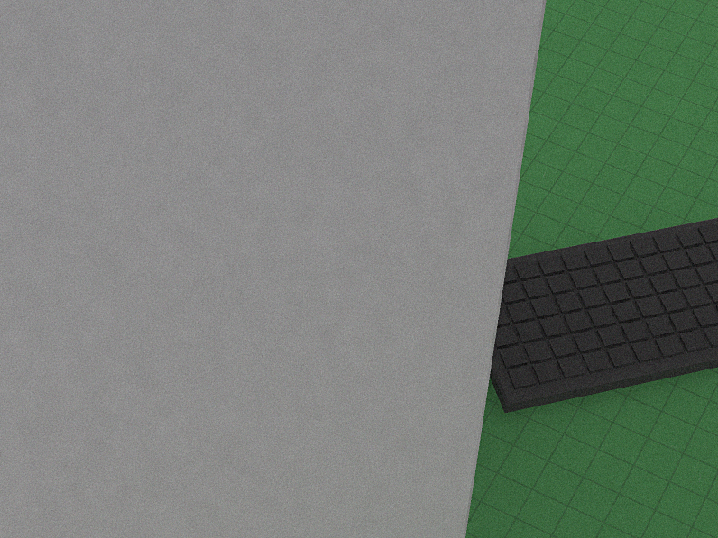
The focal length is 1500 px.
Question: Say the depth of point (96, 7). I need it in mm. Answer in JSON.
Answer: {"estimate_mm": 437}

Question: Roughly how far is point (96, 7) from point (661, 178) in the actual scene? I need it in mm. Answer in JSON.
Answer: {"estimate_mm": 856}

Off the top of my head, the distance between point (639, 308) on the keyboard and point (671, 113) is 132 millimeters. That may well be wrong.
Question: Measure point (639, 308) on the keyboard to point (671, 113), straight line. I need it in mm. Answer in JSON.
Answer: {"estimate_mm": 237}

